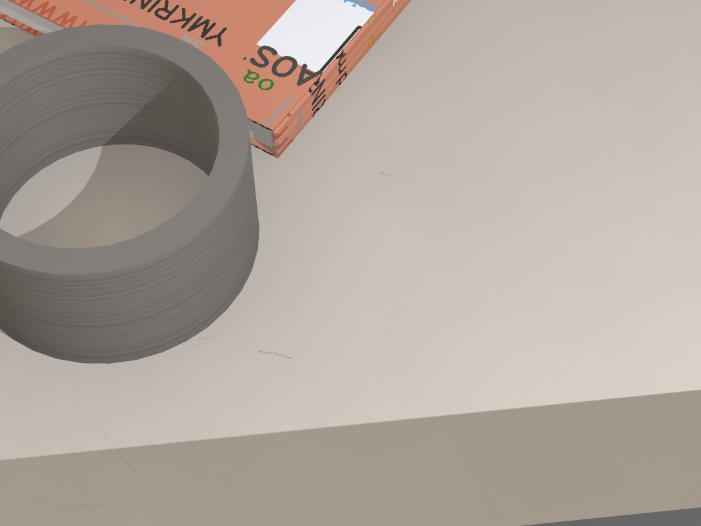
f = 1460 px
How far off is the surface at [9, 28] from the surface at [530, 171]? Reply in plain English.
A string stretched from the surface at [530, 171] to the surface at [9, 28] would measure 191 millimetres.
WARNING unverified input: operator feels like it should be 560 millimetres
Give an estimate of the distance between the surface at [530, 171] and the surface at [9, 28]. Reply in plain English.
Taking depth into account, the surface at [530, 171] and the surface at [9, 28] are 191 millimetres apart.
